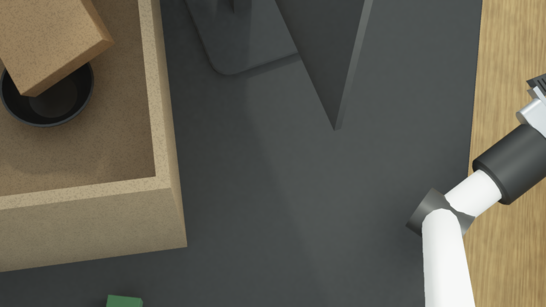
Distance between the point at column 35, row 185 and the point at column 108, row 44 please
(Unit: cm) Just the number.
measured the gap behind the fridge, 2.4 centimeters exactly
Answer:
20
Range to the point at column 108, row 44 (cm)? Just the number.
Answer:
102
